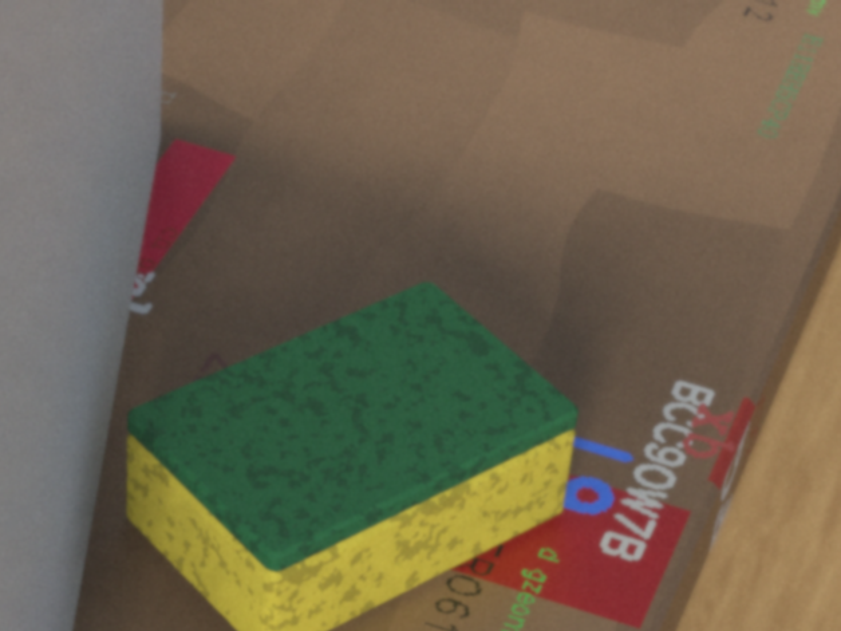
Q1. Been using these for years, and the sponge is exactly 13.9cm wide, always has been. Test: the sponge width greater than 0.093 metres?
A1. yes

